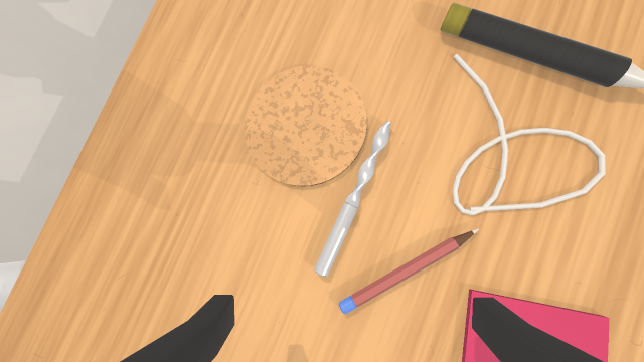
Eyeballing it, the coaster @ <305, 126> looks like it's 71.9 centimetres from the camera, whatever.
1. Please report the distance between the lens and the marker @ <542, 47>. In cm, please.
17.7 centimetres
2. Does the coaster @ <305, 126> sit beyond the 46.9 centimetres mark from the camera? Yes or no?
no
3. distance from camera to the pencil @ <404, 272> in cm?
17.7 centimetres
